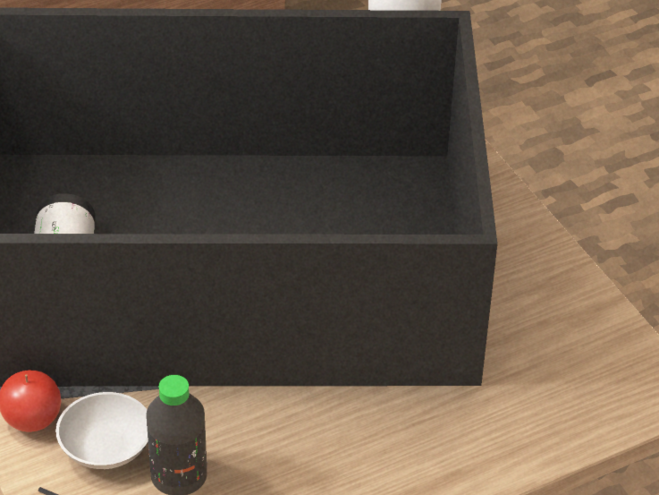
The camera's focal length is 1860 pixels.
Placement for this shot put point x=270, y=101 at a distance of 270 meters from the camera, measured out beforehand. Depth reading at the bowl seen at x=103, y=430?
I'd estimate 2.01 meters.
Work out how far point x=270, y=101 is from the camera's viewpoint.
270 meters can't be right. It looks like about 2.28 meters.
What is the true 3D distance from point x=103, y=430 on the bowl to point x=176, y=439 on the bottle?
~0.15 meters
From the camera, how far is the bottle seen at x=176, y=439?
Somewhere near 1.89 meters.
